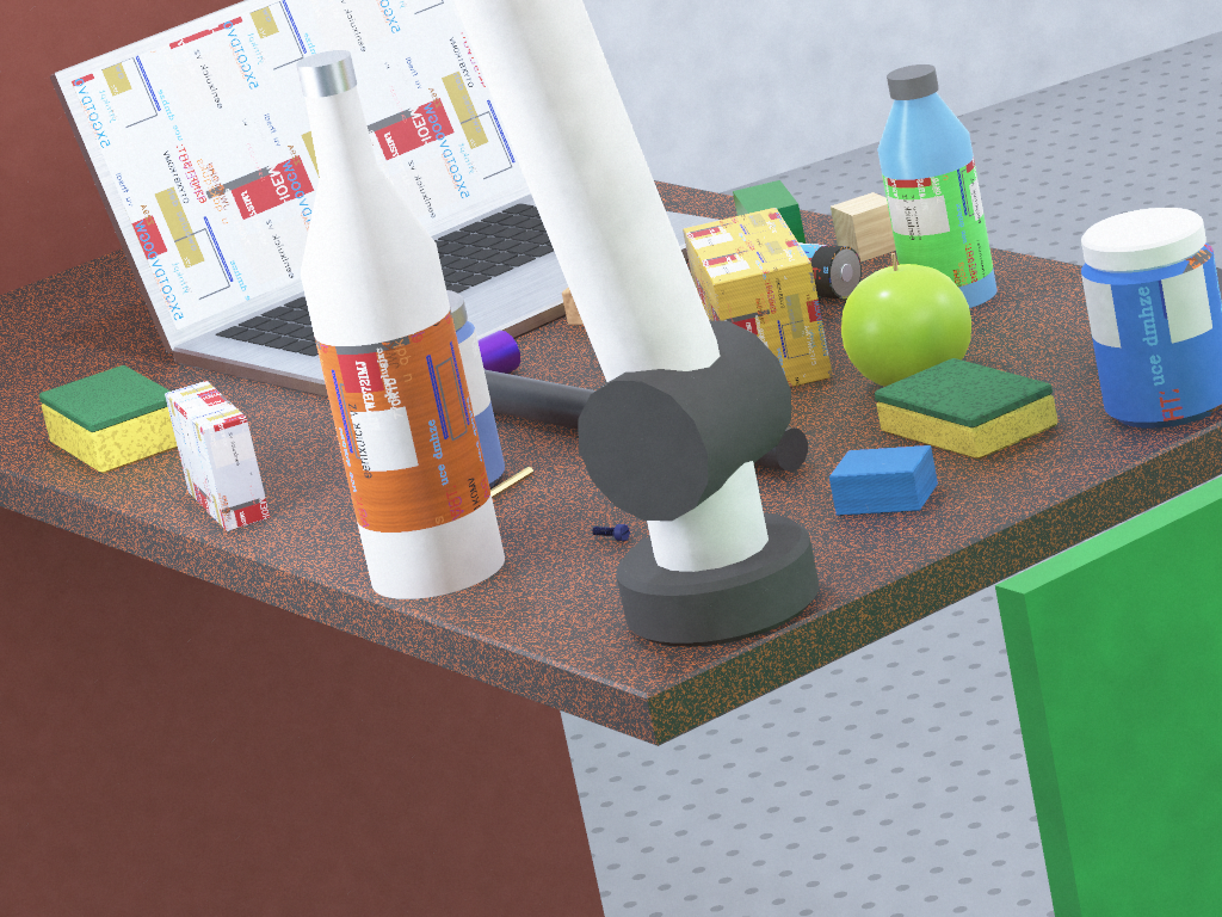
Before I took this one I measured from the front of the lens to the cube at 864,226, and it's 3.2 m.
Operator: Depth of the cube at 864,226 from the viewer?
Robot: 3.2 m
